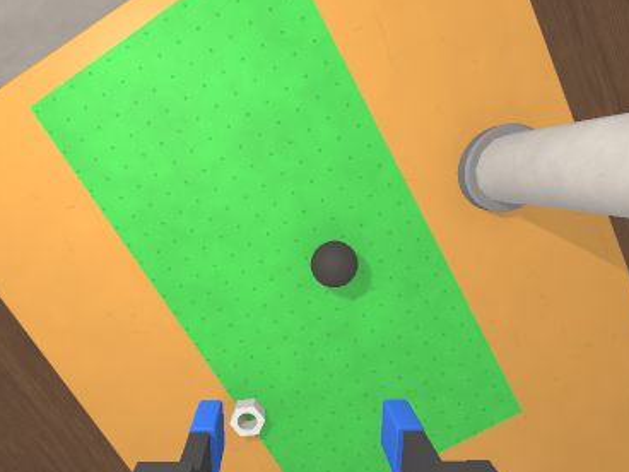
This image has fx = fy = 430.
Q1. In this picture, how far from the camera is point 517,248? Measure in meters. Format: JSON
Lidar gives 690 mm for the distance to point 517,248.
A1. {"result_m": 0.69}

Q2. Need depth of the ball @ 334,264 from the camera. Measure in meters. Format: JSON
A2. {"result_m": 0.592}

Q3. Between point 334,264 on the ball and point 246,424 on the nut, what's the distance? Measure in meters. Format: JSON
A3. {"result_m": 0.316}

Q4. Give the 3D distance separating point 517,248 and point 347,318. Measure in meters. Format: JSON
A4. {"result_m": 0.276}

